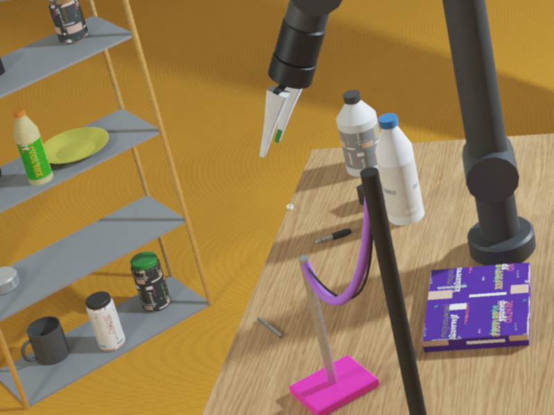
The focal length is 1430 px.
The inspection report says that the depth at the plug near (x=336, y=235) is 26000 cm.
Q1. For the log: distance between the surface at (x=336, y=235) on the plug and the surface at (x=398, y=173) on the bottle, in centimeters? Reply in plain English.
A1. Just about 15 cm.

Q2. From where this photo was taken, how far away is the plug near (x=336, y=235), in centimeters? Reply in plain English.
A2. I think there's been a mix-up: it looks like 234 cm, not 26000 cm.

